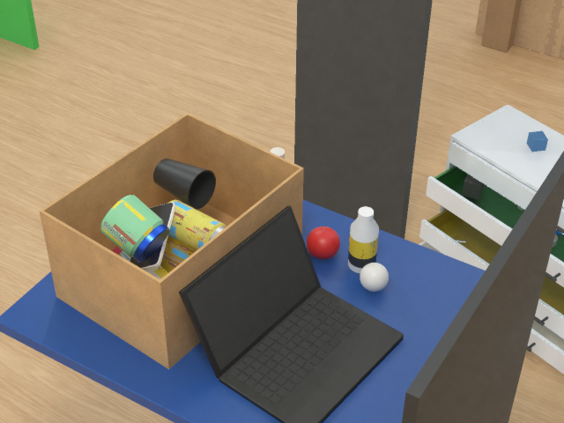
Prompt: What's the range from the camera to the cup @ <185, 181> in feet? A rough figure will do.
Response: 6 ft

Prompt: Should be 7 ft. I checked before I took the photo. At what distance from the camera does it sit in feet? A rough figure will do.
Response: 7 ft

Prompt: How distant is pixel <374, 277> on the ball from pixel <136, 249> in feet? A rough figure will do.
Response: 2 ft

